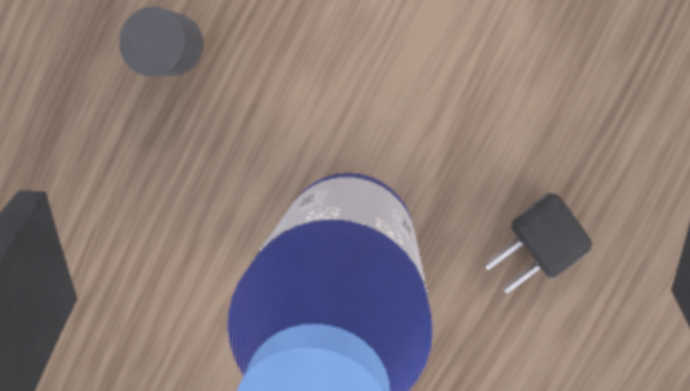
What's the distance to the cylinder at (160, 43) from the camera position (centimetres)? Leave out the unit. 25.3
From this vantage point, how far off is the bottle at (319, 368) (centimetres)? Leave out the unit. 13
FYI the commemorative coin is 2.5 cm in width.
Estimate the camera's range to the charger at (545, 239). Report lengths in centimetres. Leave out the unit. 26.9
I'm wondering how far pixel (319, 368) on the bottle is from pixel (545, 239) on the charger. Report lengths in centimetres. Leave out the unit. 16.2
